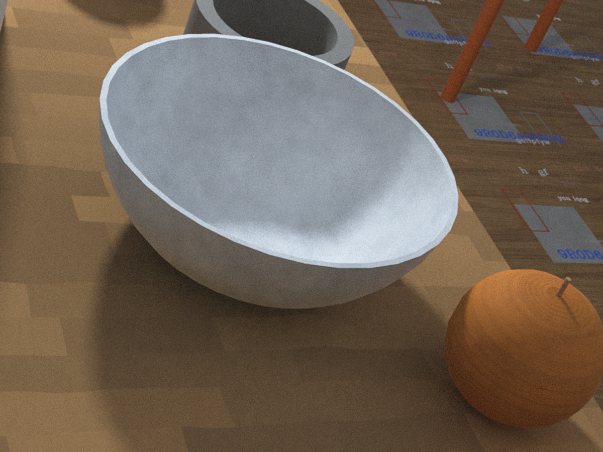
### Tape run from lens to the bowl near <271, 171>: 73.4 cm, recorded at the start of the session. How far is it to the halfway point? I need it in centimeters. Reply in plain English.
That would be 36.7 centimeters.

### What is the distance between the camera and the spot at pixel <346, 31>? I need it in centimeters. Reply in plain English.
81.6 centimeters.

